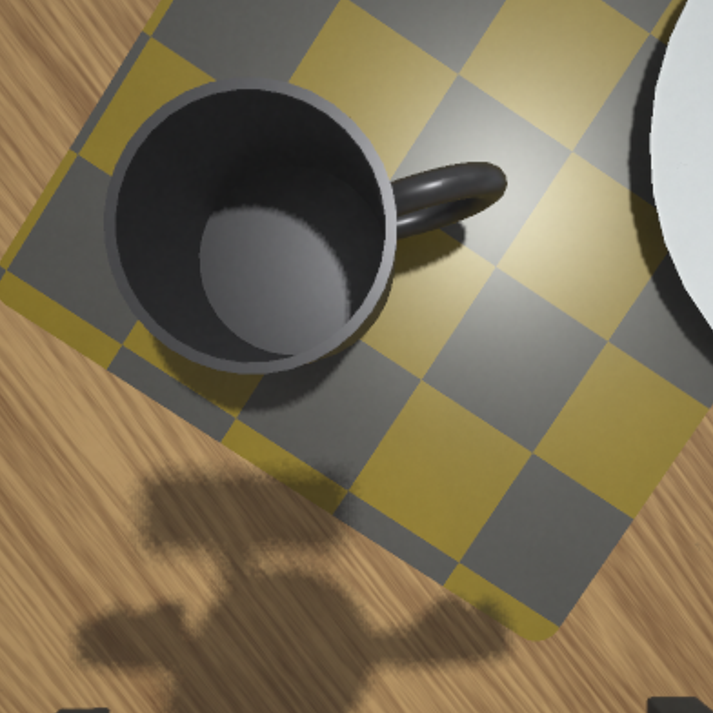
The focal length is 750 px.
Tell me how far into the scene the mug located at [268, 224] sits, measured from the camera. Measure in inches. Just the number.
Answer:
11.2
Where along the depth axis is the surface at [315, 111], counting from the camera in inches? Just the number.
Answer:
7.9
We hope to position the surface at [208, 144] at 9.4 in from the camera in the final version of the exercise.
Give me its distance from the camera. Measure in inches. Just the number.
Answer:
9.1
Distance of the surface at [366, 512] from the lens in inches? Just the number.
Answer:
11.4
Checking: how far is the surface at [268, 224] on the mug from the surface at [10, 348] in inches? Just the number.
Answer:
4.3
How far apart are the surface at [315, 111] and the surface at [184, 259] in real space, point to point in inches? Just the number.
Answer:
3.4
